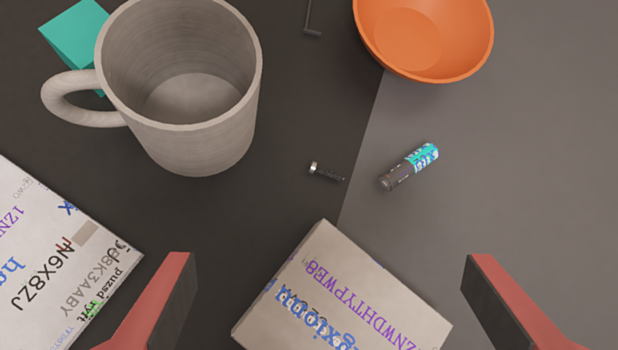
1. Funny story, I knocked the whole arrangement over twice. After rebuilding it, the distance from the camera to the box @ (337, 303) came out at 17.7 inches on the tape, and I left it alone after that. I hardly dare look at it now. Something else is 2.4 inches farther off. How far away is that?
20.1 inches
